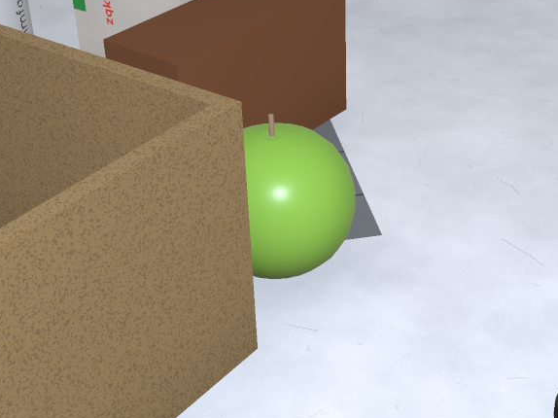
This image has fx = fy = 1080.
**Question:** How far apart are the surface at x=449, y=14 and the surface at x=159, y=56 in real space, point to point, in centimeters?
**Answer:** 30.8 cm

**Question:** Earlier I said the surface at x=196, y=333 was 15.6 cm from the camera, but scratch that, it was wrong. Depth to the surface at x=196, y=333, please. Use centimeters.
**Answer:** 42.9 cm

